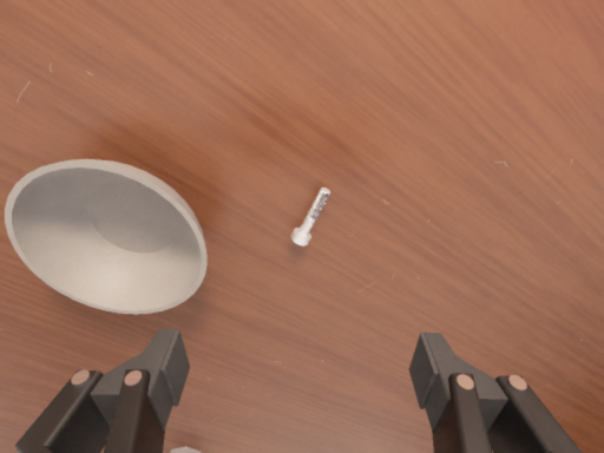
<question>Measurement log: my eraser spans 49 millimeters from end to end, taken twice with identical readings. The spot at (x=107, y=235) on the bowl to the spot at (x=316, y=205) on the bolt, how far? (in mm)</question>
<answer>126</answer>
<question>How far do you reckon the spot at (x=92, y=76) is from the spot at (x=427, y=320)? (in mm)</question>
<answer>257</answer>
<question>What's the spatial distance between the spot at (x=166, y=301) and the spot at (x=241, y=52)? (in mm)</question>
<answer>140</answer>
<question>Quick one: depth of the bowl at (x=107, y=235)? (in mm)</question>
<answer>200</answer>
